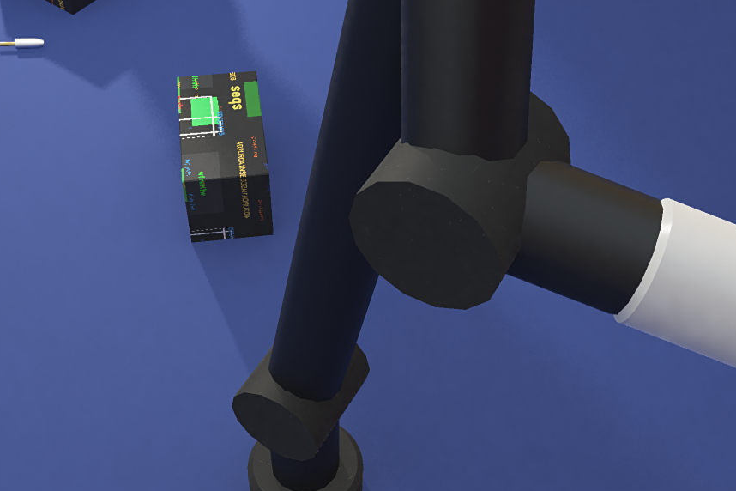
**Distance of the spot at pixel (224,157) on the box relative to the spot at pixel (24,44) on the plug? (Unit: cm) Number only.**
33.1

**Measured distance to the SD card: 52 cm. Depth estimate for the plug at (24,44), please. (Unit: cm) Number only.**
108.7

